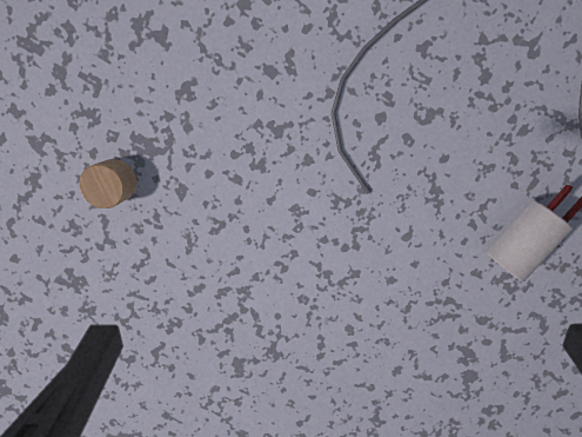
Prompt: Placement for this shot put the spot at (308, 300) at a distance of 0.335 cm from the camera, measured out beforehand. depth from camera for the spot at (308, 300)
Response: 0.335 cm can't be right. It looks like about 0.335 meters.

